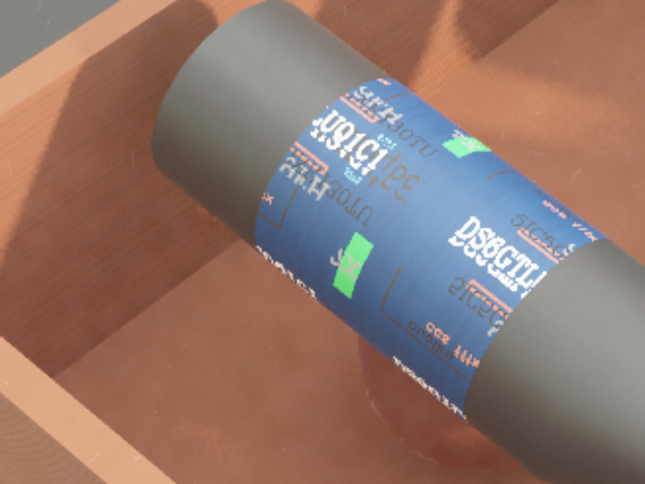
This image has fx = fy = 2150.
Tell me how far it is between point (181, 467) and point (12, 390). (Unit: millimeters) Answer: 135 mm
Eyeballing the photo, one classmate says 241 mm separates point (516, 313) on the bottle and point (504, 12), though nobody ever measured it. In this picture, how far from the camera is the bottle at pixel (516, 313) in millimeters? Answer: 528 mm
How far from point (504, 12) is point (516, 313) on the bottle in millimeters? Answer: 247 mm
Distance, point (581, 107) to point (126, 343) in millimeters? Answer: 182 mm
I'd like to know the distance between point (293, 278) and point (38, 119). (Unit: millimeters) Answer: 84 mm
